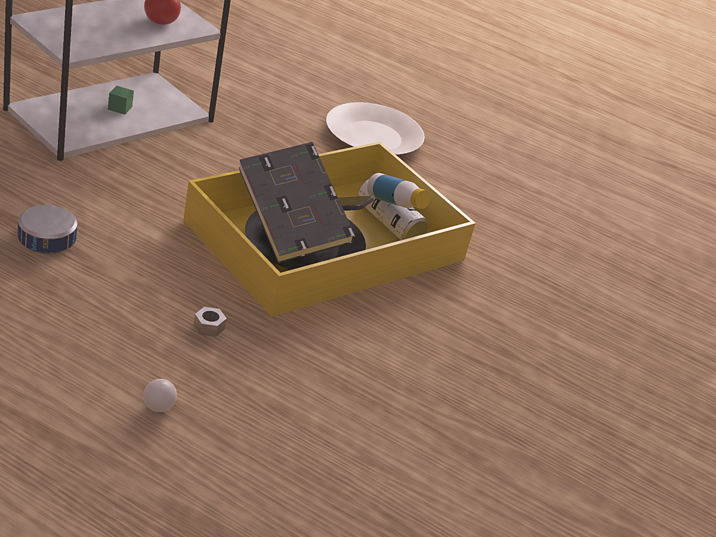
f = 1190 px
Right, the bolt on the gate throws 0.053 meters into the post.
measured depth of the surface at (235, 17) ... 2.5 meters
